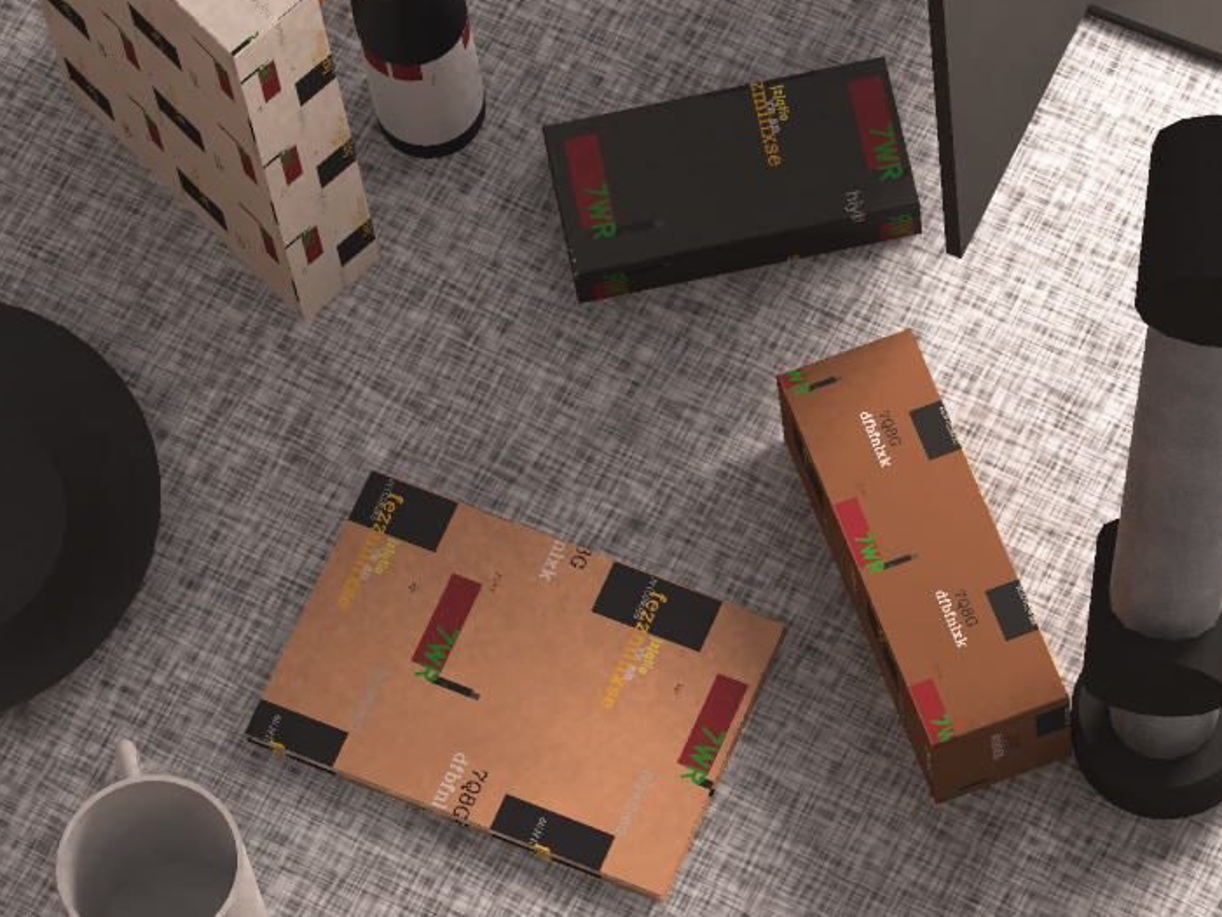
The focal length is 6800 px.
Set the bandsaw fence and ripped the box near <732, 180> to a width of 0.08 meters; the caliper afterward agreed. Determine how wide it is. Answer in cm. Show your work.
Physical size = 8.0 cm (your figure)
Answer: 8.0 cm
